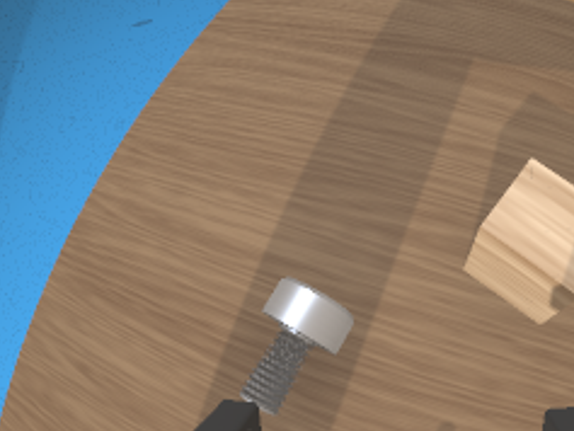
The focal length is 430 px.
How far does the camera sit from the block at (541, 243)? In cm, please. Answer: approximately 11.2cm
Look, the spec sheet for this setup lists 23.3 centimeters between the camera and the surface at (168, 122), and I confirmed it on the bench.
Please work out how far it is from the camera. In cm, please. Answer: 23.3cm
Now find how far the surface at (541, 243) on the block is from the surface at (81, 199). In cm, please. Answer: approximately 169.3cm
